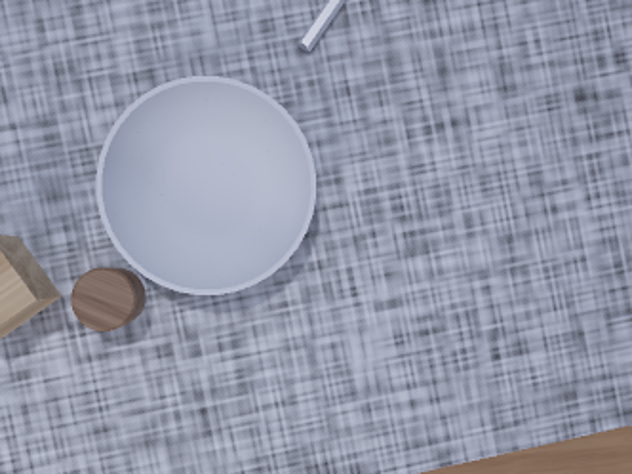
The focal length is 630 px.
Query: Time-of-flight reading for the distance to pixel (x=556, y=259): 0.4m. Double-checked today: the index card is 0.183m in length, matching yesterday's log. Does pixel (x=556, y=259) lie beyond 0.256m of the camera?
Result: yes
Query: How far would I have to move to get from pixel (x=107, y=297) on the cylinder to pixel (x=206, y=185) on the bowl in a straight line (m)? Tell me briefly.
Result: 0.089m
